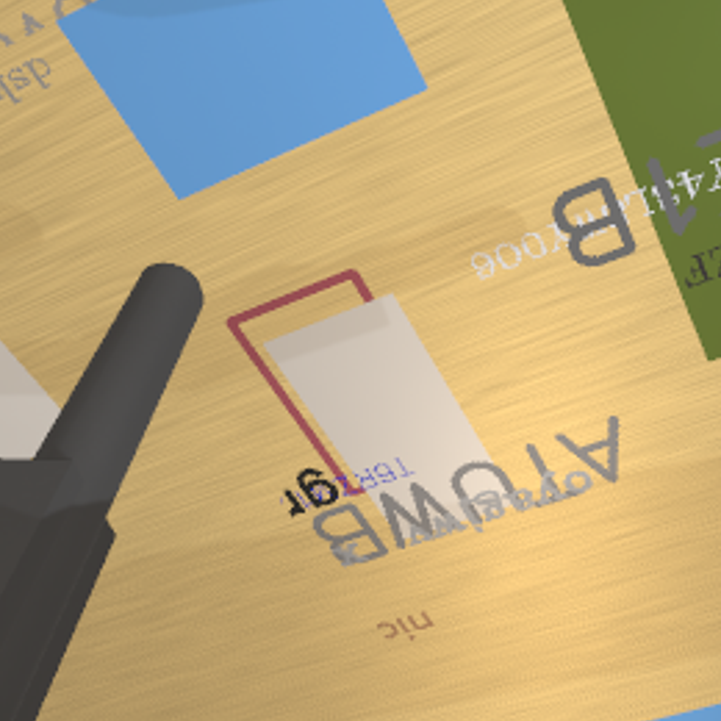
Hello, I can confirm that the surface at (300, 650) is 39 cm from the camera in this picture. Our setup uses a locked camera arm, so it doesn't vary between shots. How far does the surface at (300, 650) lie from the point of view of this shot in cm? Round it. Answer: 39 cm
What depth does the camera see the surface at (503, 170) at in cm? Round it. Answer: 22 cm
